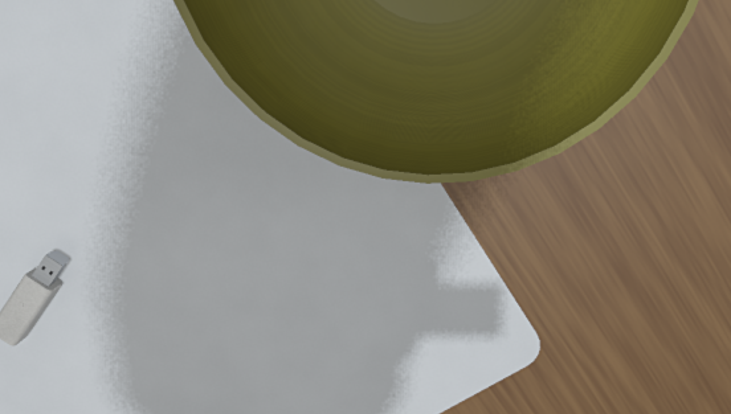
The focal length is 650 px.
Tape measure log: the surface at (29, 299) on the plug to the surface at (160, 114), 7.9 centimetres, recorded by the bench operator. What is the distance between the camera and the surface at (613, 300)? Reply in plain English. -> Depth: 22.4 centimetres.
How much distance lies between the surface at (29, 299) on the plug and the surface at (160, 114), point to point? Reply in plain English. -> It comes to 7.9 centimetres.
